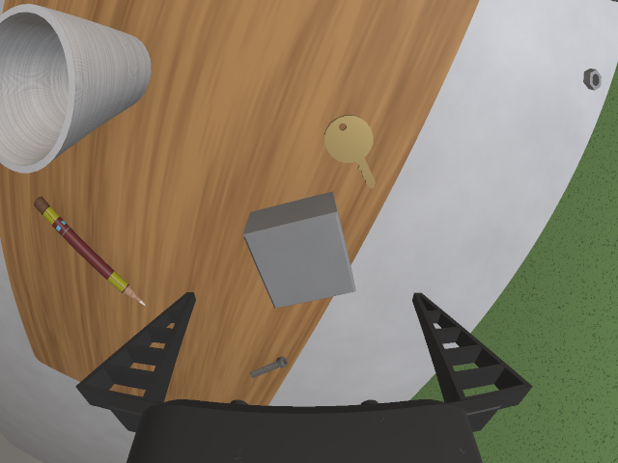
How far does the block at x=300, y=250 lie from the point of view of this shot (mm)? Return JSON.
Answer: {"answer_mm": 166}
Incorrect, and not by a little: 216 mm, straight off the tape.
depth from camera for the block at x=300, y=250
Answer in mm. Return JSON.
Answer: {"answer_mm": 216}
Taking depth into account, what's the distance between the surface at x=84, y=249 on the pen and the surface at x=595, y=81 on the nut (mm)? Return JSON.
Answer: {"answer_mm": 488}
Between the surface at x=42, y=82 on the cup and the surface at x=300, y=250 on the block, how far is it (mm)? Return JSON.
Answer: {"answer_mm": 212}
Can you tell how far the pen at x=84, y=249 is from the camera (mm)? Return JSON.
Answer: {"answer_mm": 248}
